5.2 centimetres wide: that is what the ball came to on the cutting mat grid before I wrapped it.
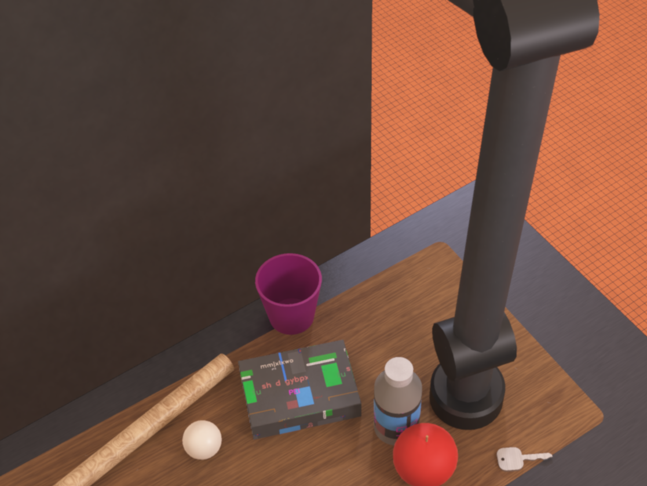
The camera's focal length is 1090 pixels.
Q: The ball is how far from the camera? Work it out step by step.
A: Physical size = 5.2 cm (your figure)
Opposite edges: (182, 439), (221, 439)
Size in pixels = 221 − 182 = 39 px
Distance = focal length × physical size ÷ size in pixels = 1090 × 5.2 ÷ 39 = 145.3 cm
